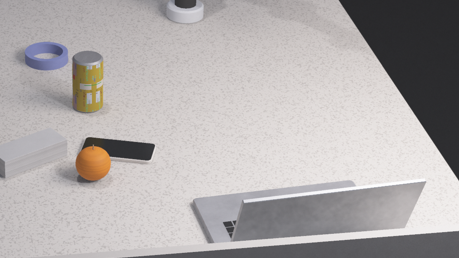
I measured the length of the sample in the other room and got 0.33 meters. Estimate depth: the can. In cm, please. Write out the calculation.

Actual span ≈ 13.3 cm
Opposite edges: (87, 51), (87, 112)
Span in pixels = 112 − 51 = 61 px
Focal length ≈ 1290 px
Distance from the camera = focal length × actual span ÷ span in pixels = 1290 × 13.3 ÷ 61 = 281.3 cm
